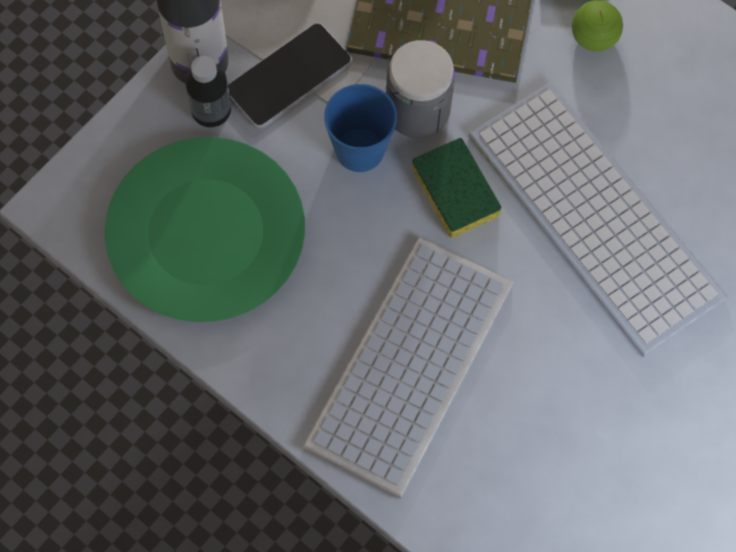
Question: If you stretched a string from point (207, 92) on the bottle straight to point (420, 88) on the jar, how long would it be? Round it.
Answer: 26 cm

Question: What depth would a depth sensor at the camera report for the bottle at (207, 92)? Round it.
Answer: 189 cm

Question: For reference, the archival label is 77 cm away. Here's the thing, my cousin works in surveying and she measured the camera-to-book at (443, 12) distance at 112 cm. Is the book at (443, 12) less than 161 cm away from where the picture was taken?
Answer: yes

